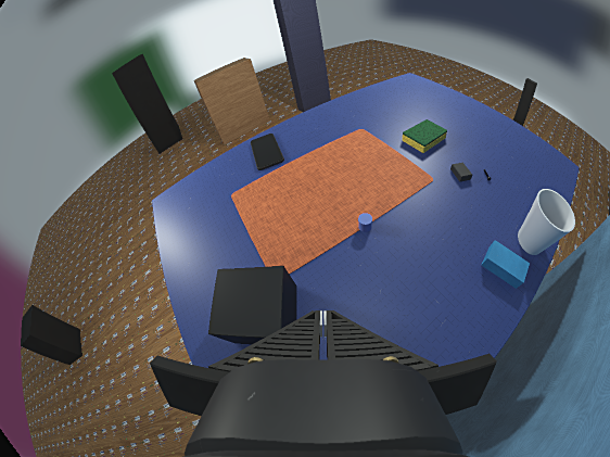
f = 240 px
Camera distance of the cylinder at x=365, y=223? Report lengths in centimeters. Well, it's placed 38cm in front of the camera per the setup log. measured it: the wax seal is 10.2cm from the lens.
38cm
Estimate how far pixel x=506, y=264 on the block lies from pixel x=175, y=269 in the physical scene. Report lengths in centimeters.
about 60.1cm
